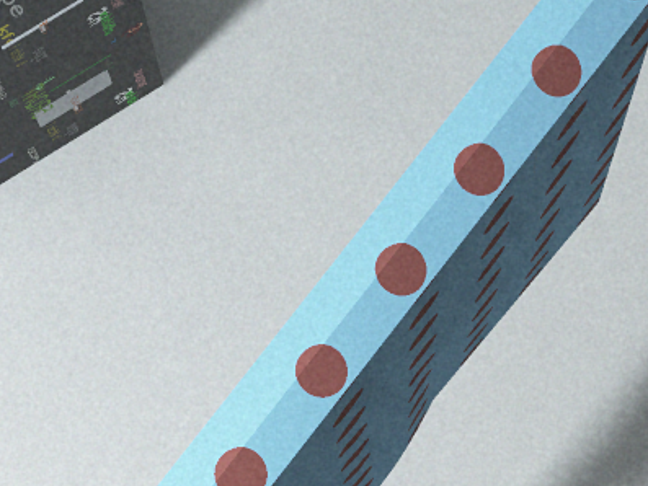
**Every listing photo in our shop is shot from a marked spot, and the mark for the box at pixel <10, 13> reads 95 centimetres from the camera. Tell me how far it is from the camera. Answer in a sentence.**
It's 95 centimetres, as stated.

